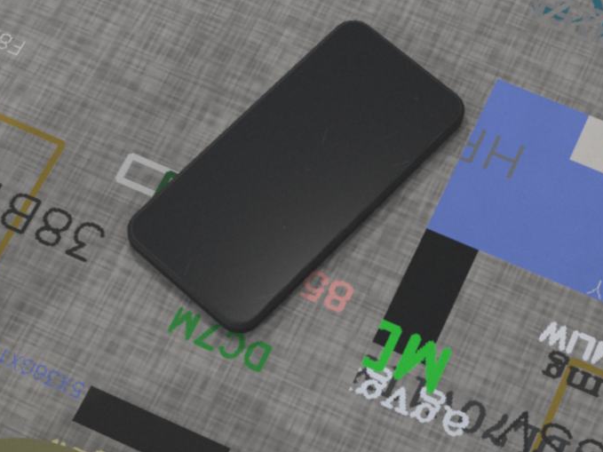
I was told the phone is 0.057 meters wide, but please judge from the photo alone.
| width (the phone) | 0.068 meters |
